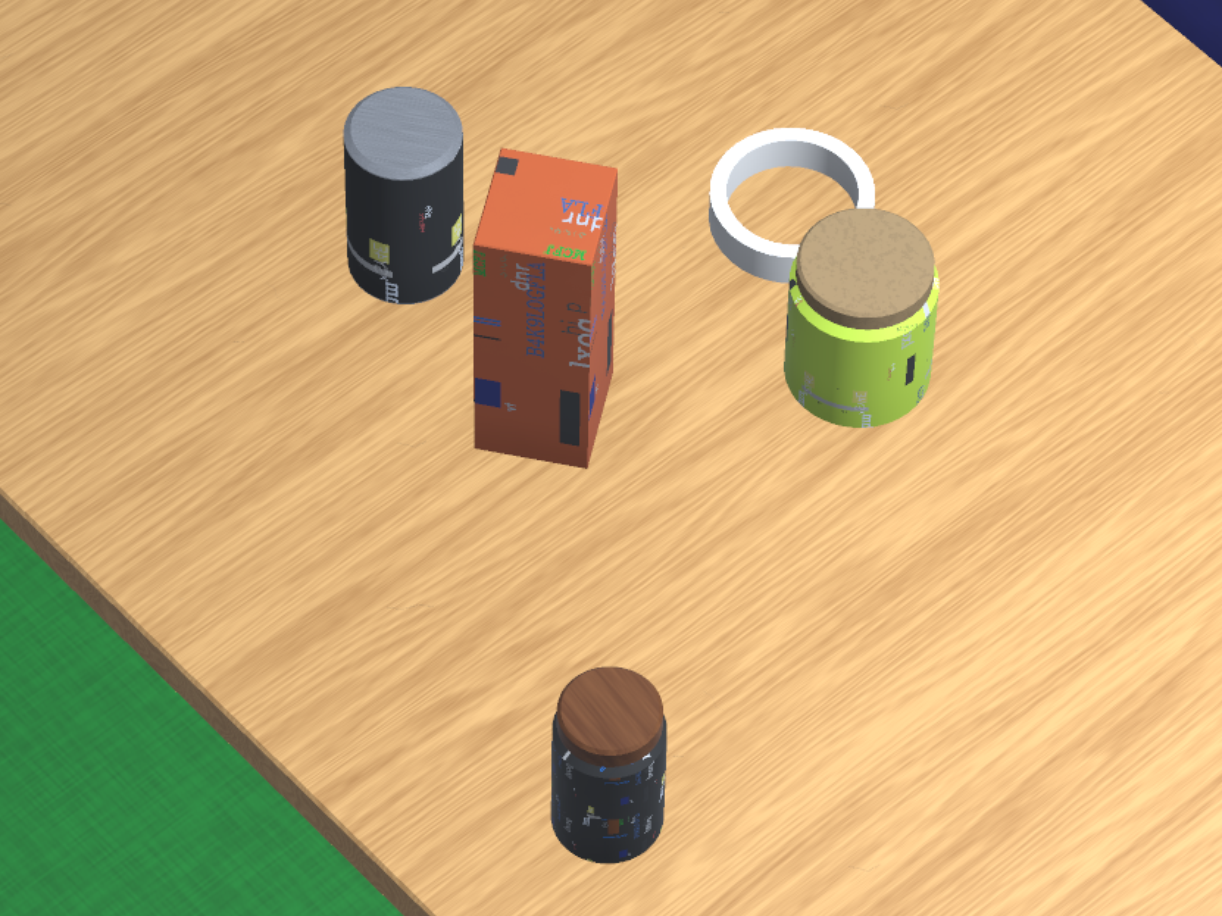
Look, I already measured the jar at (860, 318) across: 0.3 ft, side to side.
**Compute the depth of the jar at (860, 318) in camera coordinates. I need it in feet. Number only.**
12.2

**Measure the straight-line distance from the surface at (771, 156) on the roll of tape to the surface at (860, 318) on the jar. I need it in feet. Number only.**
0.8

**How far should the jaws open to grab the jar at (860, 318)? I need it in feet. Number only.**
0.3

